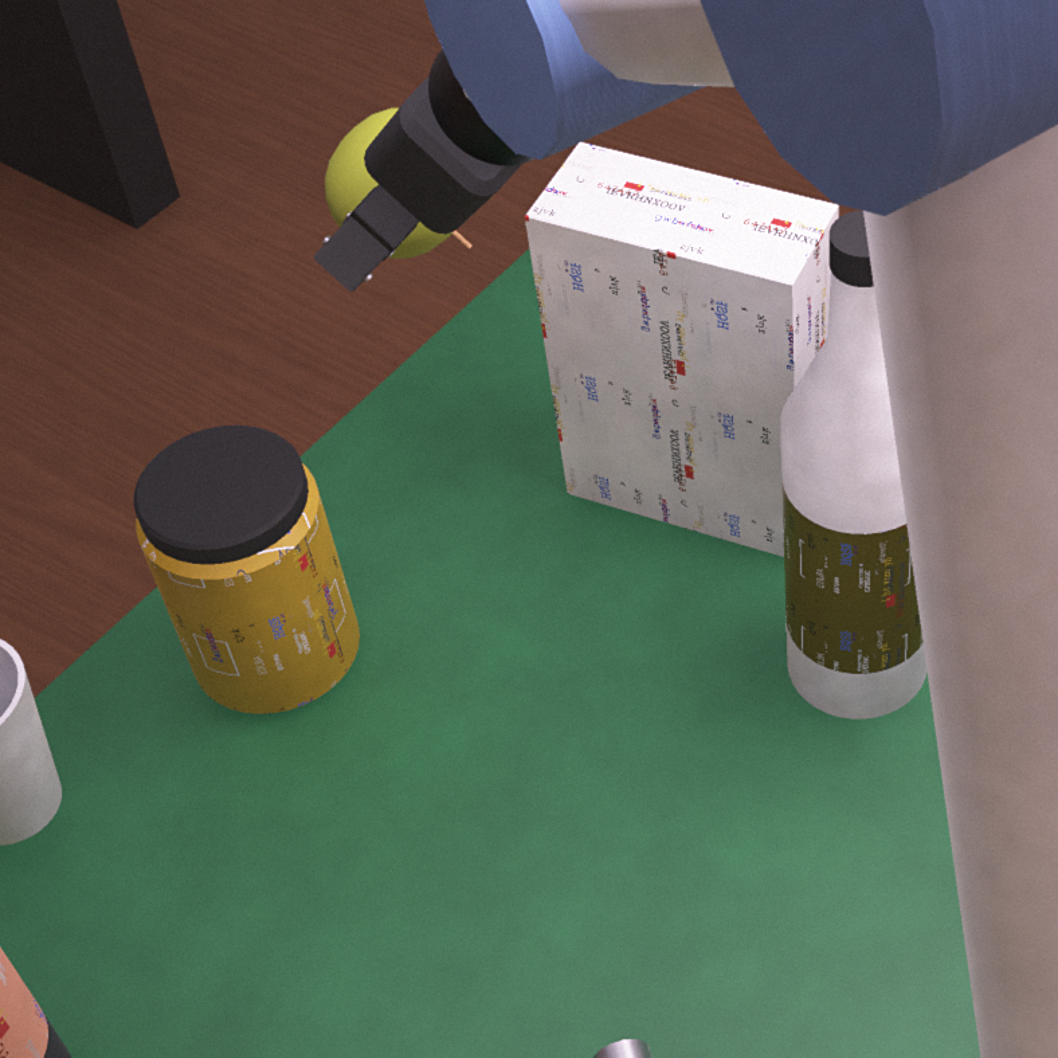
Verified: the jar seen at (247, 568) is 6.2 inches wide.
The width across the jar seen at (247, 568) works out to 6.2 inches.
